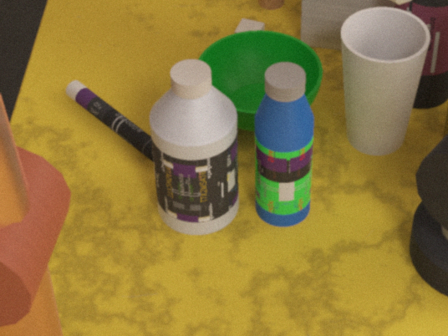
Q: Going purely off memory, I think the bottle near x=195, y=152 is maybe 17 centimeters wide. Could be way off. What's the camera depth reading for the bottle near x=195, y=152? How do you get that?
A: Physical span ≈ 6.5 cm
Edges: (152, 148), (236, 146)
Apparent span = √((236 − 152)² + (148 − 146)²) = 84 px
Focal length ≈ 1110 px
Depth = focal length × physical span / apparent span = 1110 × 6.5 / 84 = 85.9 cm
